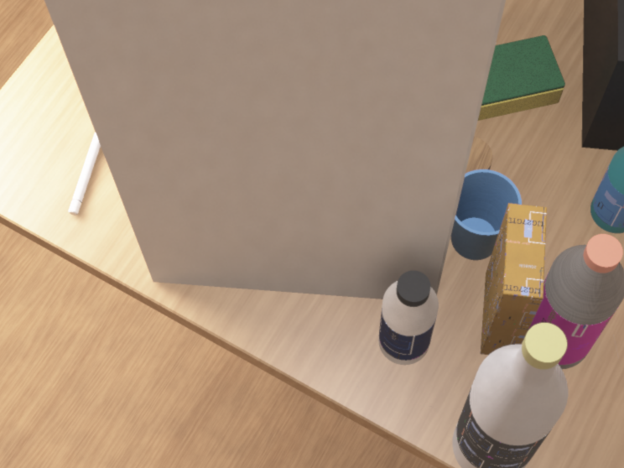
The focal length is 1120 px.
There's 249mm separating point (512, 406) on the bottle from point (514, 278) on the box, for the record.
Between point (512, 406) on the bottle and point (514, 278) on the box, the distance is 249mm.
